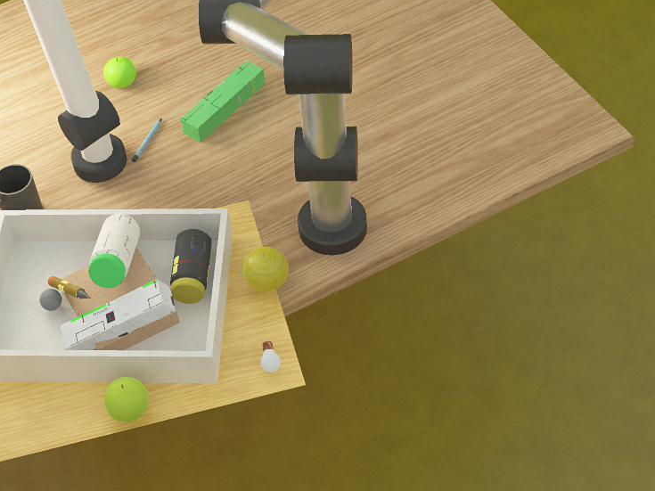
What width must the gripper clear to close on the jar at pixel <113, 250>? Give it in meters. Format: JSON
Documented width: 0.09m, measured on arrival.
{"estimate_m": 0.09}
